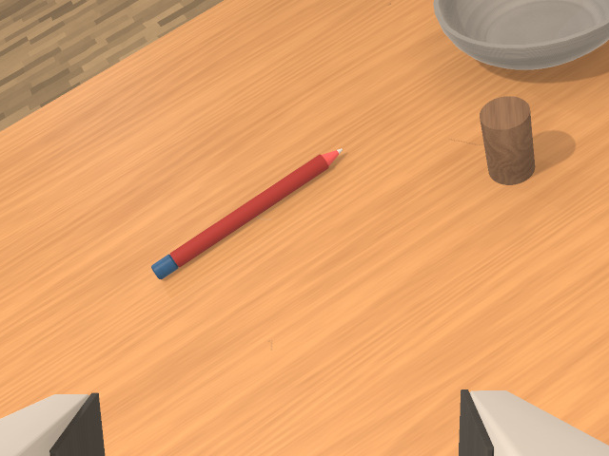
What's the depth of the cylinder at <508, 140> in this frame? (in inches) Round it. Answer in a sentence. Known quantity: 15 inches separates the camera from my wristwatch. Seen from the camera, the cylinder at <508, 140> lies at a depth of 13 inches.
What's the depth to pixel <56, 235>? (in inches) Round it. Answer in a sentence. Relative to the camera, pixel <56, 235> sits at a depth of 18 inches.
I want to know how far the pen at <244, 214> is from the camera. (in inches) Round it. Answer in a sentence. Seen from the camera, the pen at <244, 214> lies at a depth of 15 inches.
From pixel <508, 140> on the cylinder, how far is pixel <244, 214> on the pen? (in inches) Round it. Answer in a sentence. As the crow flies, pixel <508, 140> on the cylinder to pixel <244, 214> on the pen is 6 inches.
